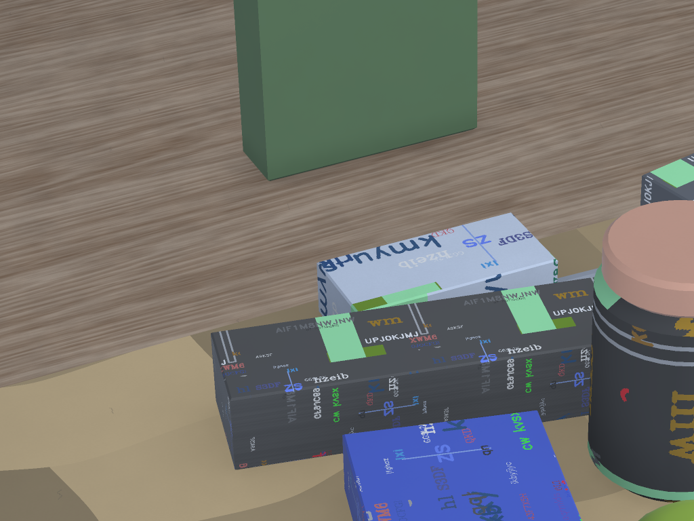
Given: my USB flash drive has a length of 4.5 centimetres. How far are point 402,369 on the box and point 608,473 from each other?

Roughly 9 centimetres

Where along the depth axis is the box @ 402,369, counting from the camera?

Roughly 85.1 centimetres

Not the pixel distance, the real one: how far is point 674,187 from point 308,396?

Roughly 17.5 centimetres

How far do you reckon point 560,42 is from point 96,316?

Roughly 76.7 centimetres

